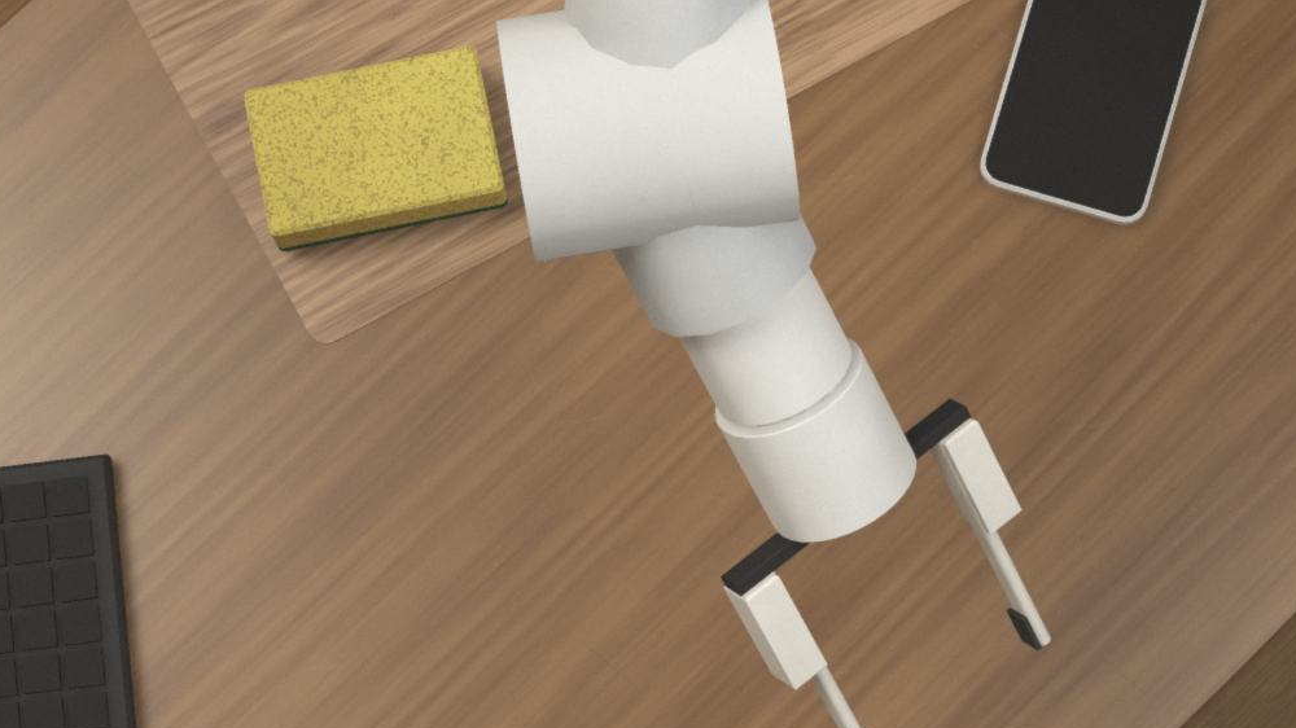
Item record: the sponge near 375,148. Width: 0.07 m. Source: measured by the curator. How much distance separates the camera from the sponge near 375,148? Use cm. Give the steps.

Actual size ≈ 7.0 cm (given)
Opposite edges: (358, 67), (391, 230)
Size in pixels = √((391 - 358)² + (230 - 67)²) = 166 px
Focal length ≈ 3580 px
Distance from the camera = focal length × actual size / size in pixels = 3580 × 7.0 / 166 = 151.0 cm
